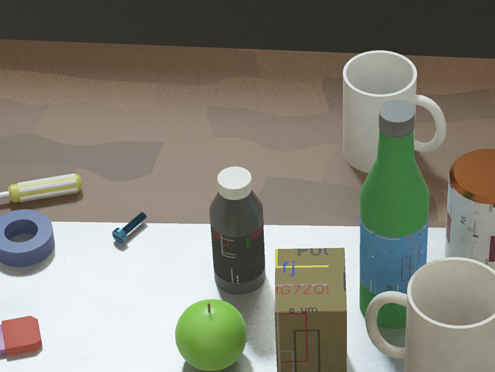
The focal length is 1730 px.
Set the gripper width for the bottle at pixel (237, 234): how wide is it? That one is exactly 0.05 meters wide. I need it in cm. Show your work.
Actual size ~ 5.0 cm (given)
So the width is 5.0 cm.
